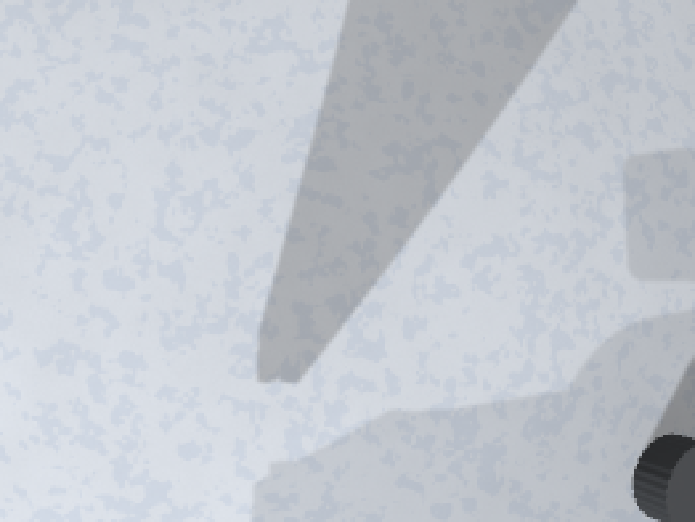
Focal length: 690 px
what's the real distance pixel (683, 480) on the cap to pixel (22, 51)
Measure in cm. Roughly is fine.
23

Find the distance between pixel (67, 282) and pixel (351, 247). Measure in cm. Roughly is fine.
8

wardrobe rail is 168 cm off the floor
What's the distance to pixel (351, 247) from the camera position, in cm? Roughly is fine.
19

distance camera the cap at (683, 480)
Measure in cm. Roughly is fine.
18

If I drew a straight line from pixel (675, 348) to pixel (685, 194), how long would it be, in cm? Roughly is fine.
5

